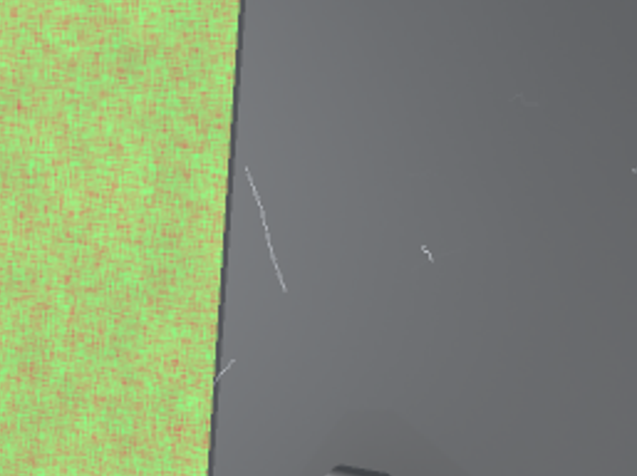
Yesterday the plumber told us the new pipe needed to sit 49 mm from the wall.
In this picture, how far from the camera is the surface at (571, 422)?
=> 183 mm.
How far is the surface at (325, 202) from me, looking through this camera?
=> 196 mm.
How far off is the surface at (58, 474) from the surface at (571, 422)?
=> 1141 mm.
